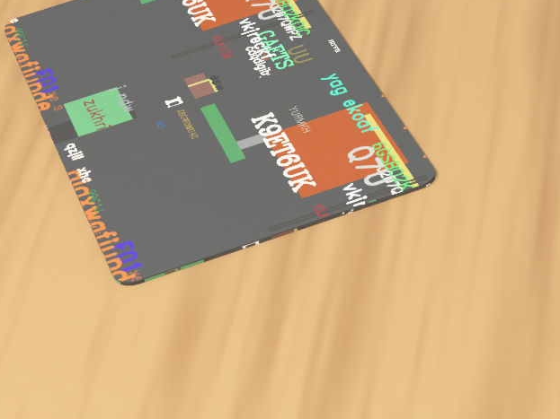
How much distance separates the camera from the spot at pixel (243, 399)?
It's roughly 31.8 cm from the lens.
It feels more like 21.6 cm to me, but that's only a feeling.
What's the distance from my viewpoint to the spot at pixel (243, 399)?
31.8 cm.
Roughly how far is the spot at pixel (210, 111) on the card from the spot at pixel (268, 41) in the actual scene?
2.1 cm
